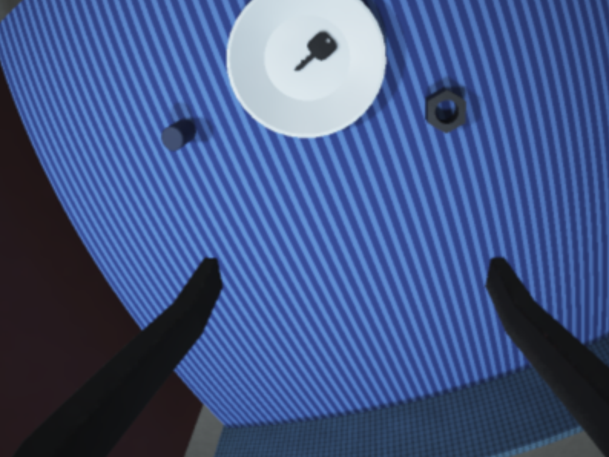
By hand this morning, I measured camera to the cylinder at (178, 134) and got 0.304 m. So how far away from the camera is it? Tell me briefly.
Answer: The depth is 0.304 m.
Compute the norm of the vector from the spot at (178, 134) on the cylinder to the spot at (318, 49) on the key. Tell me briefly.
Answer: It comes to 0.13 m.
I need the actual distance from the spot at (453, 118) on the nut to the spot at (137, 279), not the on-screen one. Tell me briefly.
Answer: Straight line: 0.368 m.
